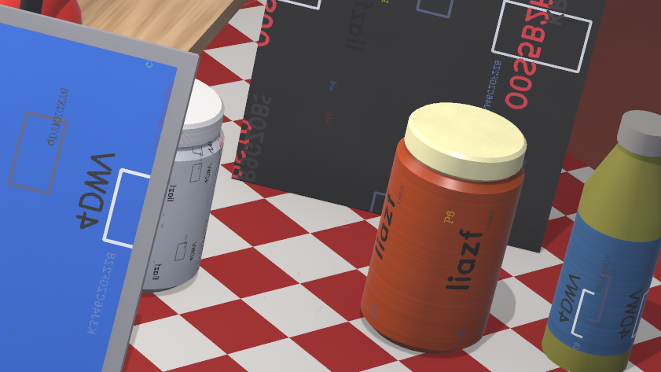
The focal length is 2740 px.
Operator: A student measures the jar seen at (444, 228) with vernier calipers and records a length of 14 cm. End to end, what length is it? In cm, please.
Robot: 14 cm
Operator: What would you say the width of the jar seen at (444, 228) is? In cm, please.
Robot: 7 cm
